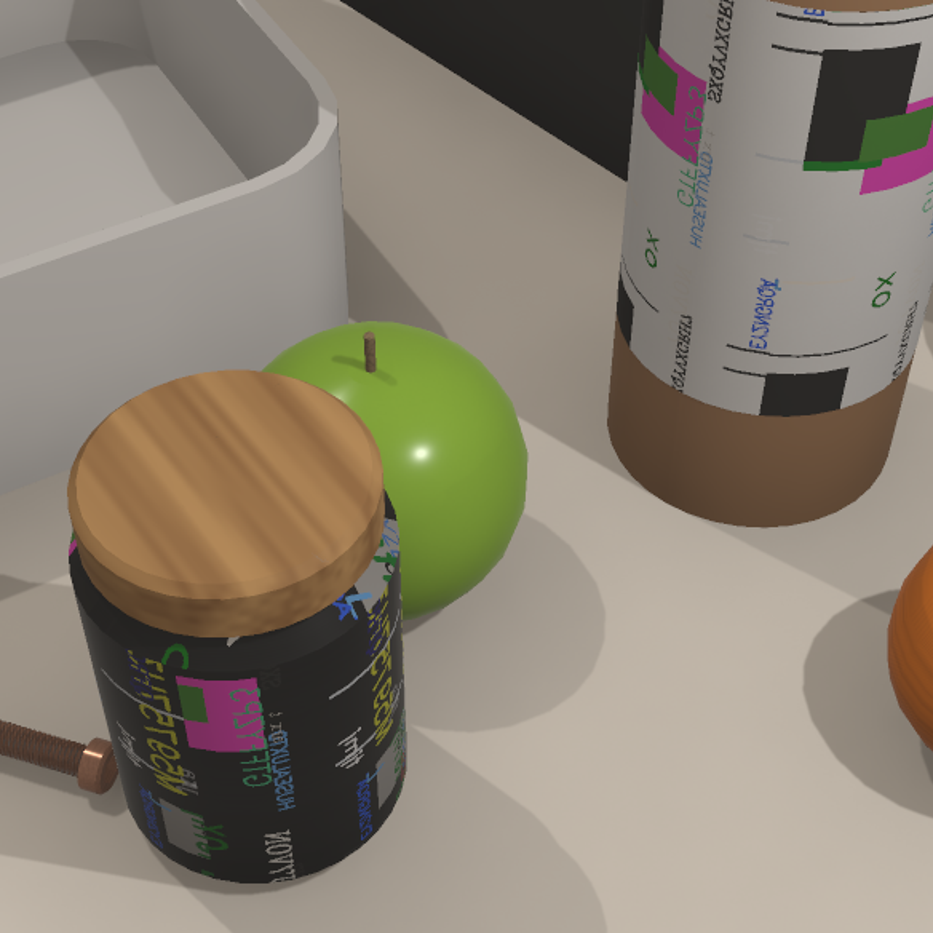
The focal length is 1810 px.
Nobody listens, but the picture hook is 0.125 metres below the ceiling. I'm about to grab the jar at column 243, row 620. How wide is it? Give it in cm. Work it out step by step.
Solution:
Depth: about 35.7 cm
Edges: (86, 632), (402, 621)
Apparent size = sqrt((402 - 86)^2 + (632 - 621)^2) = 316 px
Real size = depth * apparent size / focal length = 35.7 * 316 / 1810 = 6.2 cm
